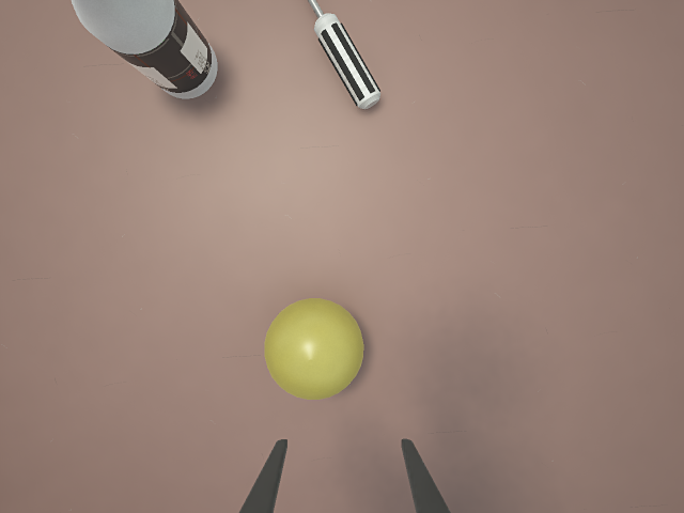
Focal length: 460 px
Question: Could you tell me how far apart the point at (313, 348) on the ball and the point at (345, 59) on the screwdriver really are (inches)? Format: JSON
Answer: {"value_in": 7.7}

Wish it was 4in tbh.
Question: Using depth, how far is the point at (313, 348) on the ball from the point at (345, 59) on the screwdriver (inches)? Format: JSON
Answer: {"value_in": 7.7}

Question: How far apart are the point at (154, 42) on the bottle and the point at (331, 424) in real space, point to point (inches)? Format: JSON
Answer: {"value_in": 10.9}

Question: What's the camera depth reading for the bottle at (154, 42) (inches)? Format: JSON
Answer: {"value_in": 9.5}

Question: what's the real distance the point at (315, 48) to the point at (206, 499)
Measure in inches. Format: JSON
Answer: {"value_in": 13.6}

